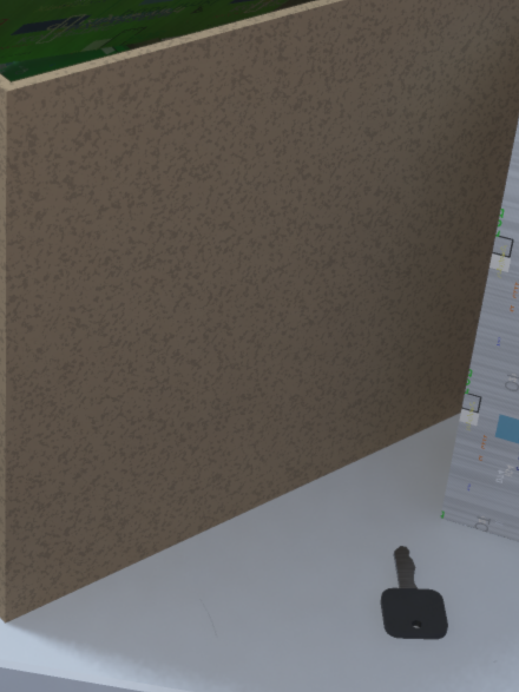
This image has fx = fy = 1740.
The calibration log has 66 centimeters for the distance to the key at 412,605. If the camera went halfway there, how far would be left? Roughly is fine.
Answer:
It works out to 33 centimeters.
